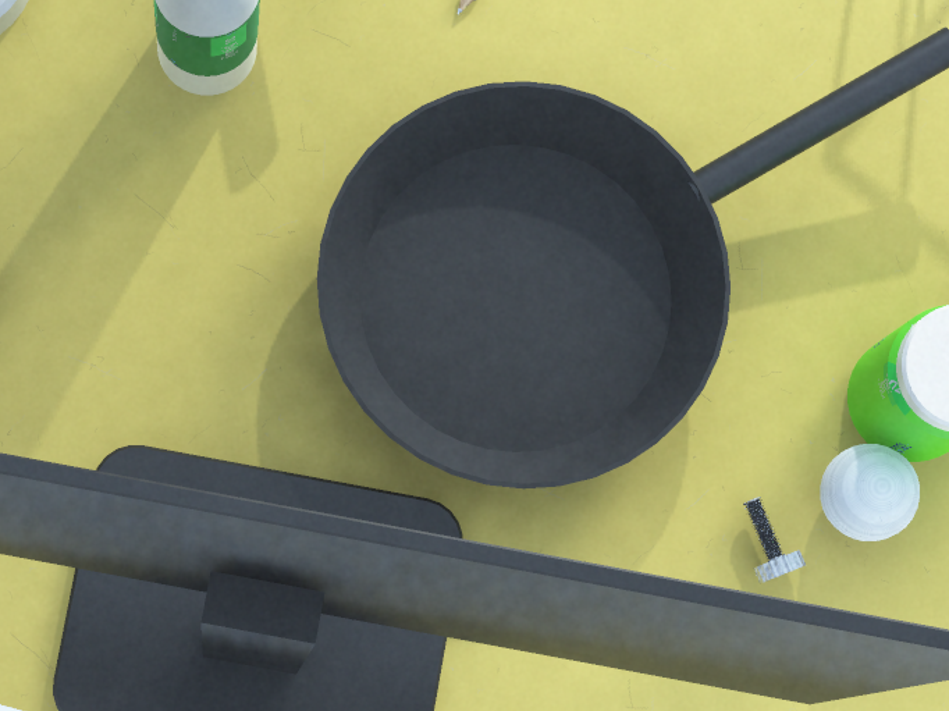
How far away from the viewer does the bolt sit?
146.8 centimetres
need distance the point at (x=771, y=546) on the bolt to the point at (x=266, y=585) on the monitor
40.1 centimetres
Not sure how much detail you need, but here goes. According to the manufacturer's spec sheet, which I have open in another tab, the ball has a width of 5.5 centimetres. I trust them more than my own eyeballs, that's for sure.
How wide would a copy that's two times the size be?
11 centimetres
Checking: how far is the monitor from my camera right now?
118.7 centimetres
